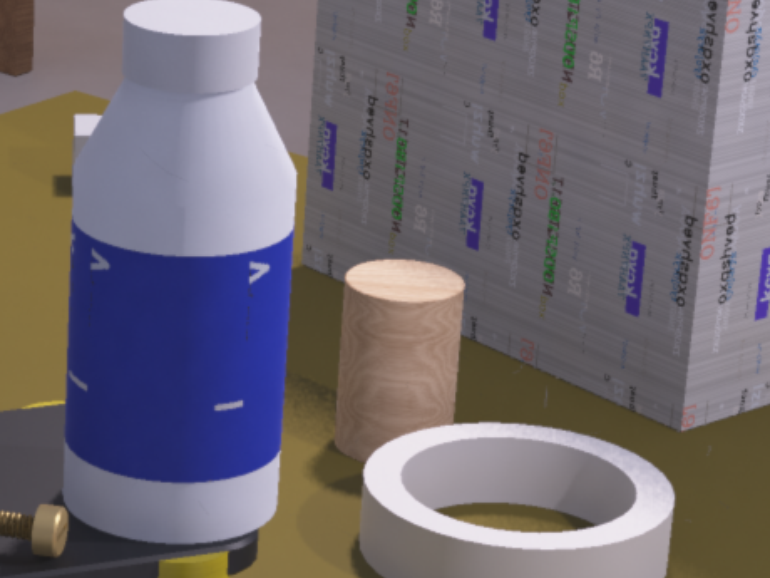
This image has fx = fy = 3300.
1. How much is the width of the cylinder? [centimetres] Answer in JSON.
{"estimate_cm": 4}
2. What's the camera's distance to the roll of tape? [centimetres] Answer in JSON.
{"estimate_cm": 102.4}
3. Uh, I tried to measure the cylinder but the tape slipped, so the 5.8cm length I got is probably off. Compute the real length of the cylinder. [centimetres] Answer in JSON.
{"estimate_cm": 6.2}
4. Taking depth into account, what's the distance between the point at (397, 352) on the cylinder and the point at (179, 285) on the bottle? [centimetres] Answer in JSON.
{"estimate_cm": 41.5}
